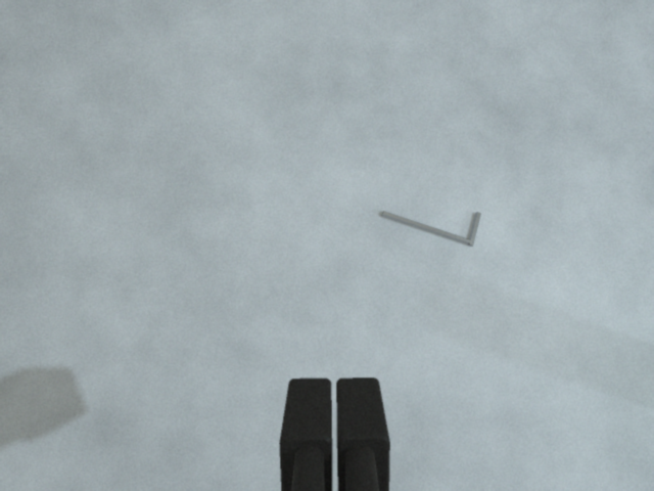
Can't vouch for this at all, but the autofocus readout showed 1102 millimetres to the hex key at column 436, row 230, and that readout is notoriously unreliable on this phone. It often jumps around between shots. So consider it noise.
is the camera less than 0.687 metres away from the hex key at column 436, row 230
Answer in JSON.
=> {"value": true}
